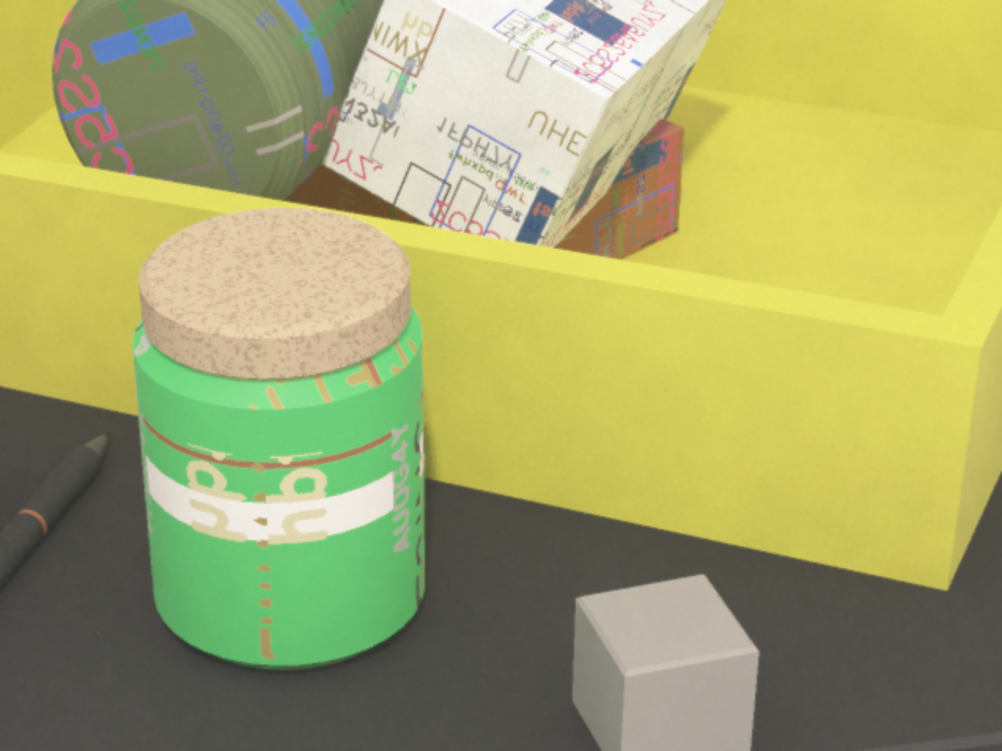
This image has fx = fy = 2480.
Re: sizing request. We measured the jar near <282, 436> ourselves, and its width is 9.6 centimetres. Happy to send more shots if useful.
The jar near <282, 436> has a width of 9.6 centimetres.
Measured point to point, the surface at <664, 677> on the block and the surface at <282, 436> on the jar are 14.7 centimetres apart.
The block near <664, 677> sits 80 centimetres from the camera.
